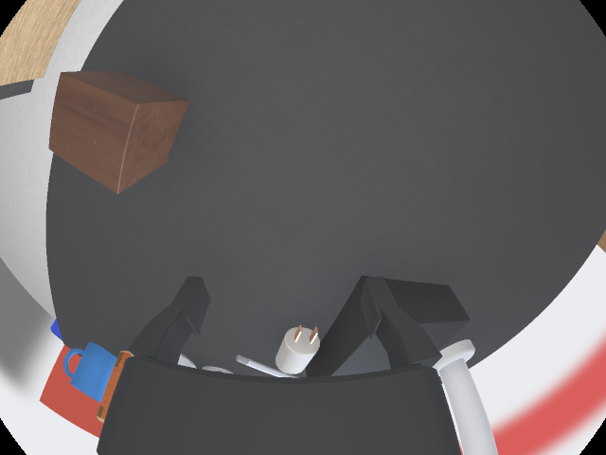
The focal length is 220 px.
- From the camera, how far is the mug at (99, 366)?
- 20.2 cm
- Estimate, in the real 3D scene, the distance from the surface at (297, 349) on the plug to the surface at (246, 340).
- 5.9 cm
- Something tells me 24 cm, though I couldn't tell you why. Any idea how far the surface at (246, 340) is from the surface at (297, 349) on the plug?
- 5.9 cm
